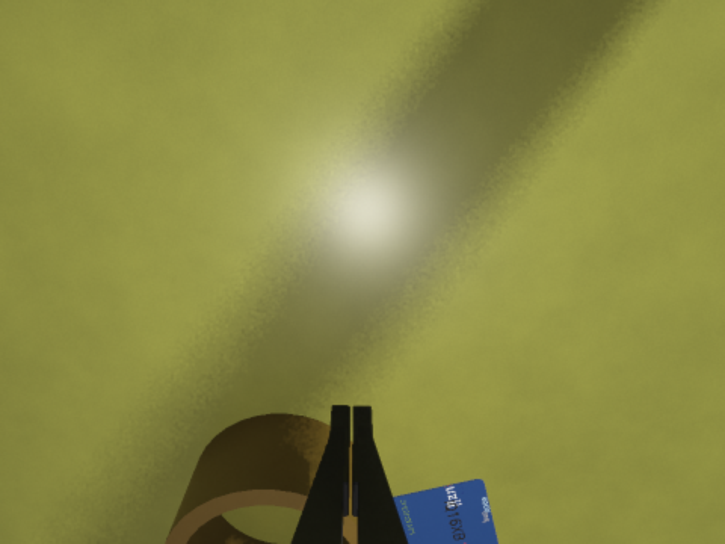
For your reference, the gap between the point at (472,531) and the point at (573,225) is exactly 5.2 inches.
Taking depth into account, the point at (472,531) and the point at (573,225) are 5.2 inches apart.
